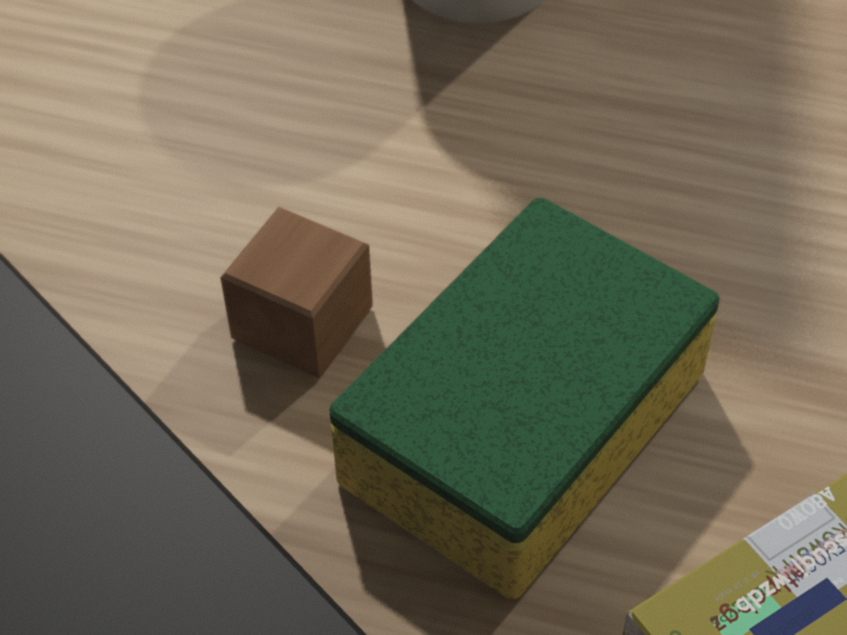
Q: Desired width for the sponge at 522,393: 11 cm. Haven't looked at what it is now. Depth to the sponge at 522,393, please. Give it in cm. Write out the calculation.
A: Physical span ≈ 6.3 cm
Edges: (427, 306), (625, 468)
Span in the image = √((625 − 427)² + (468 − 306)²) = 256 px
Focal length ≈ 1570 px
Distance = focal length × physical span / span in the image = 1570 × 6.3 / 256 = 38.6 cm
